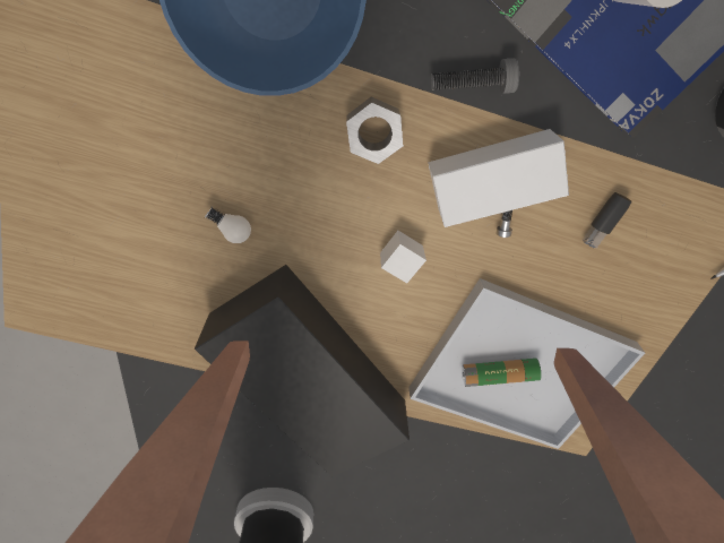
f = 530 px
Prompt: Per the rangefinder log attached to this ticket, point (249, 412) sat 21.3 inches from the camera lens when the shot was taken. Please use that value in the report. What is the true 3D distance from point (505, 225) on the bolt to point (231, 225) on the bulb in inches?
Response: 8.6 inches

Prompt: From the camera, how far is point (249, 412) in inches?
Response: 21.3 inches

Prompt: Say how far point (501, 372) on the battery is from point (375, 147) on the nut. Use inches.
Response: 9.5 inches

